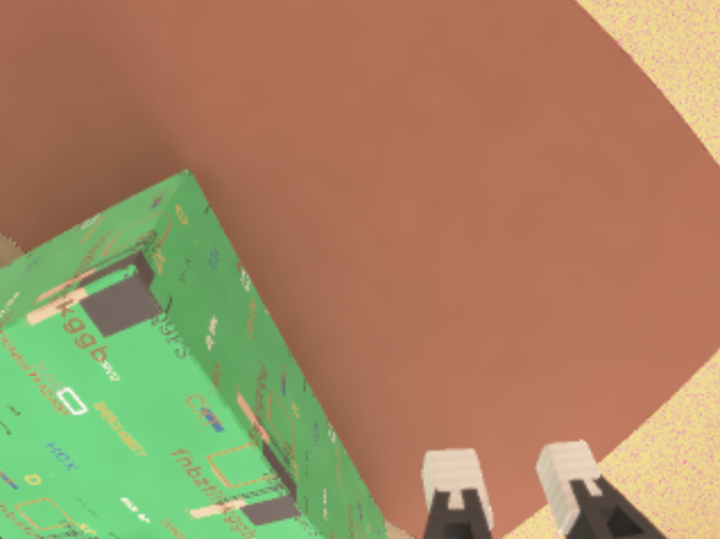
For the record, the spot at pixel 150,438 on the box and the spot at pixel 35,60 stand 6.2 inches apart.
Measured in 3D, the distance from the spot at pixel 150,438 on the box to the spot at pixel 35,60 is 6.2 inches.
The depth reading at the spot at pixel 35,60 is 7.1 inches.
